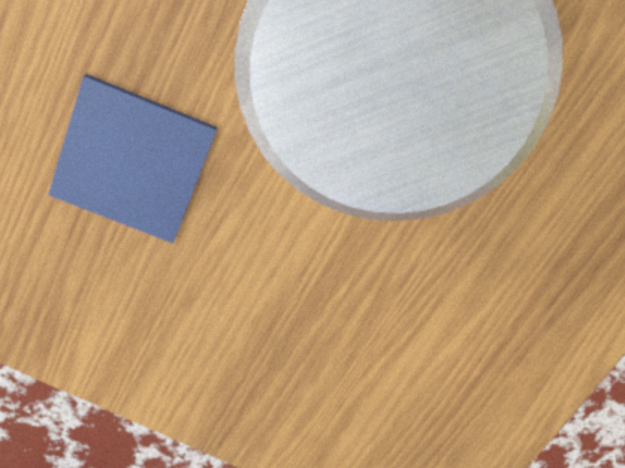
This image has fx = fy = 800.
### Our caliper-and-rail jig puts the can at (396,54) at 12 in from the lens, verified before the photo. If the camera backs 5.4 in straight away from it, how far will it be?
17.4 in

